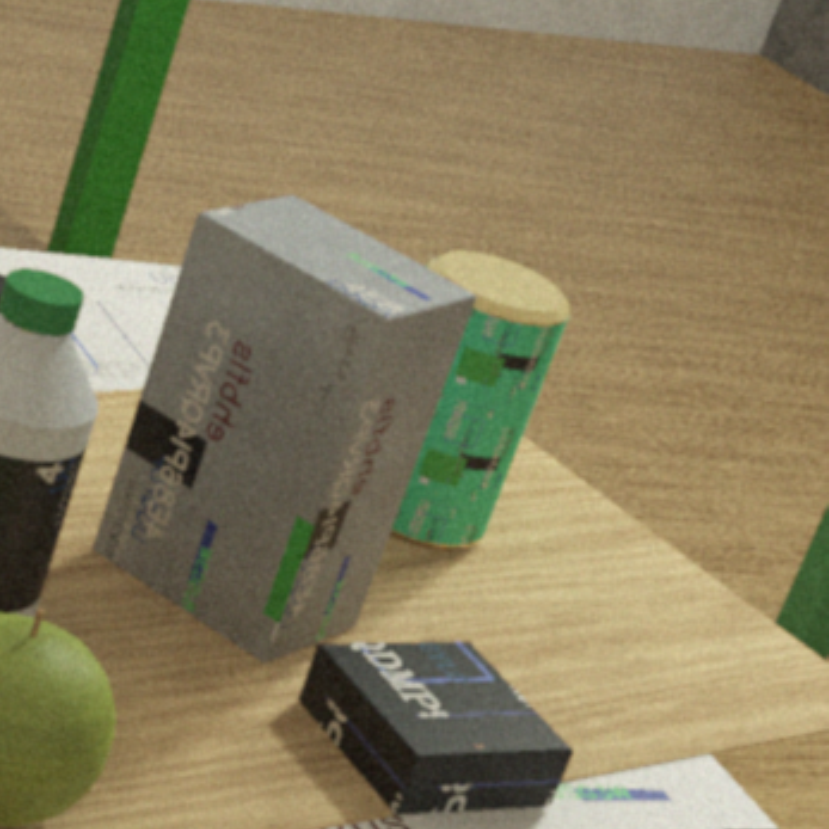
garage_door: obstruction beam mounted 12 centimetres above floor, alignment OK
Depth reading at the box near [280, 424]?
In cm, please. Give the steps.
Physical size ≈ 11.3 cm
Edges: (146, 380), (408, 477)
Size in the image = sqrt((408 - 146)^2 + (477 - 380)^2) = 279 px
Focal length ≈ 2680 px
Distance = focal length * physical size / size in the image = 2680 * 11.3 / 279 = 108.5 cm
